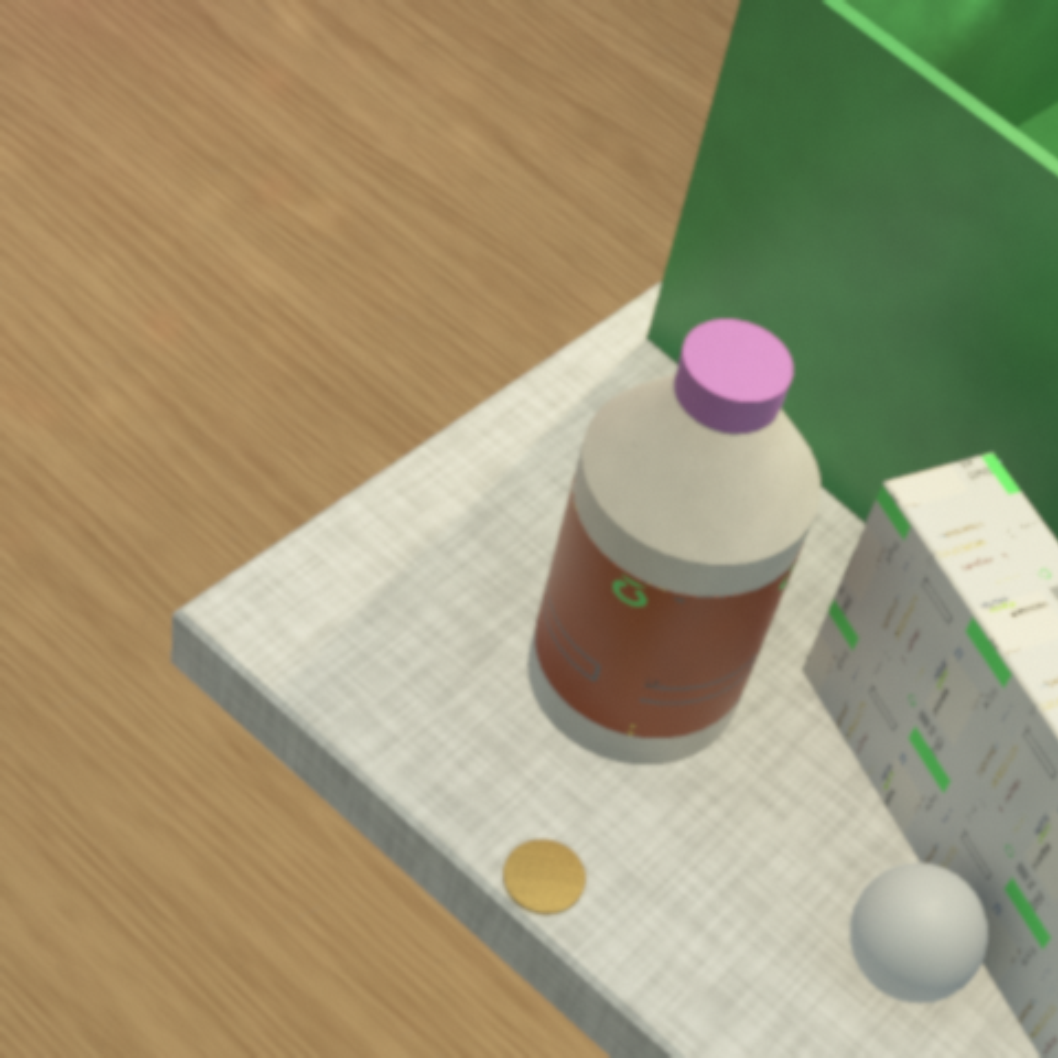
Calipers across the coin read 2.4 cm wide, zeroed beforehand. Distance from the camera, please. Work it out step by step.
Physical size ≈ 2.4 cm (as stated)
Edges: (503, 876), (585, 876)
Size in the image = 585 − 503 = 82 px
Focal length ≈ 2020 px
Depth = focal length × physical size ÷ size in the image = 2020 × 2.4 ÷ 82 = 59.1 cm
